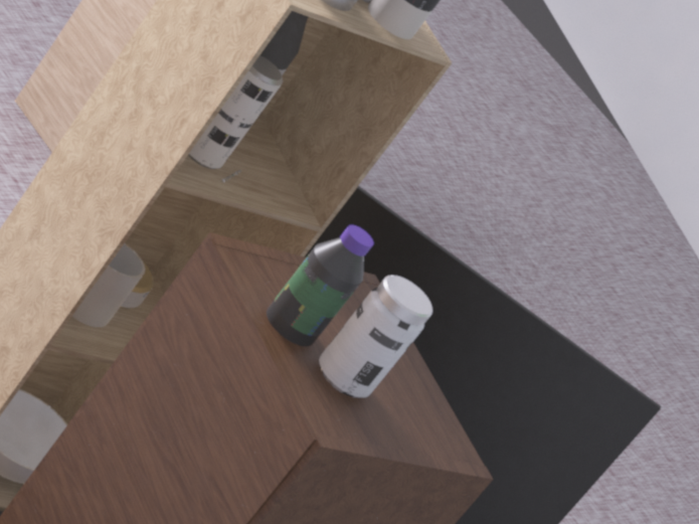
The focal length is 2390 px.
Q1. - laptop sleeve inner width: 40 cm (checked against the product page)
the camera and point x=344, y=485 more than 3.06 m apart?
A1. no

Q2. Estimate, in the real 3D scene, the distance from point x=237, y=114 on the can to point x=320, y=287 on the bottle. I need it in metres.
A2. 0.39 m

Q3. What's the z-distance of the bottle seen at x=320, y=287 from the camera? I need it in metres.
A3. 2.33 m

